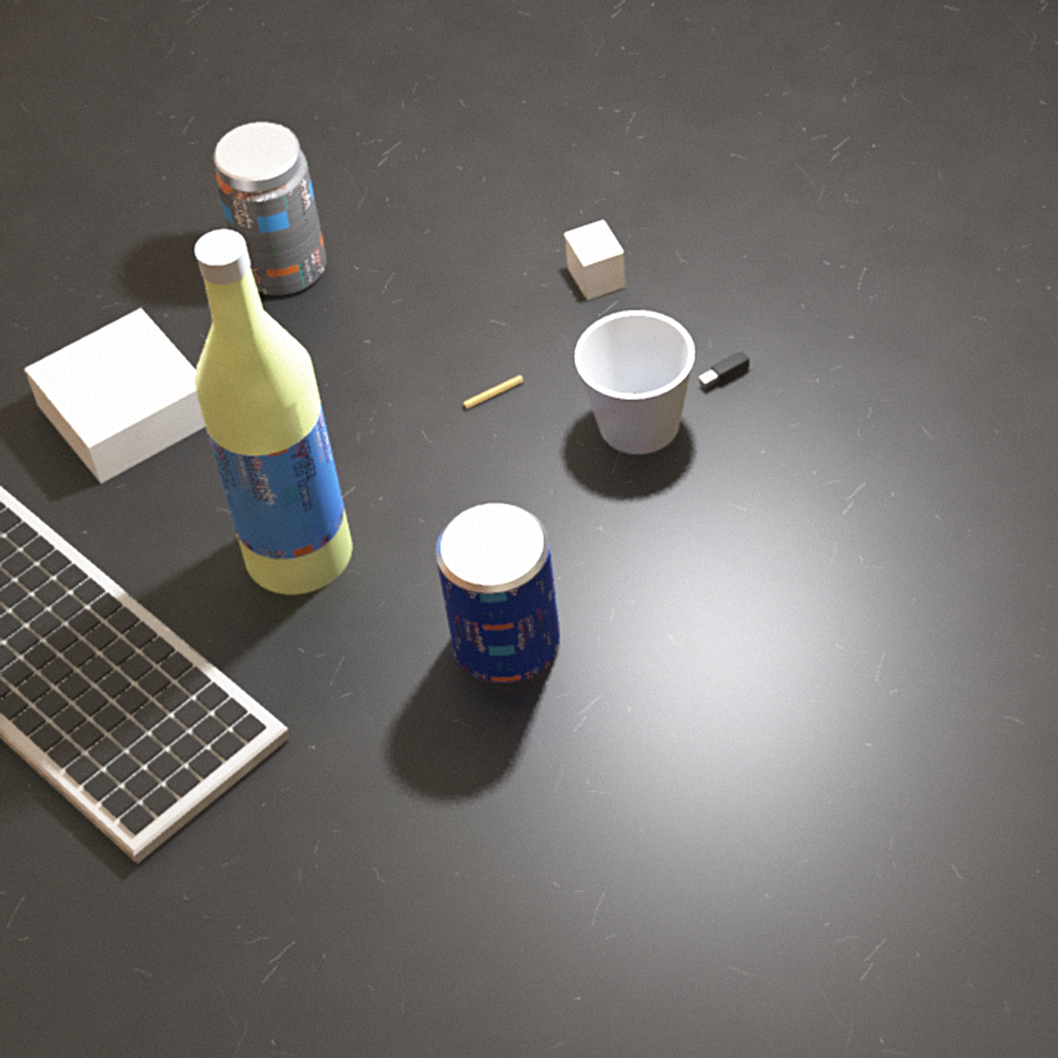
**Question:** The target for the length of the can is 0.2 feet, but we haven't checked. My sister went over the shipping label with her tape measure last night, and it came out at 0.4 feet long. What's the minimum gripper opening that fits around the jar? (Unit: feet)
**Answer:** Approximately 0.2 feet

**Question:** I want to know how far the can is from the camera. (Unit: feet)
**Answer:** Approximately 4.9 feet

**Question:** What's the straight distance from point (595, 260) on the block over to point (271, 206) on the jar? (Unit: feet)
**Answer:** Approximately 0.8 feet

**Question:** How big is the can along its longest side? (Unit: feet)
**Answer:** Approximately 0.4 feet

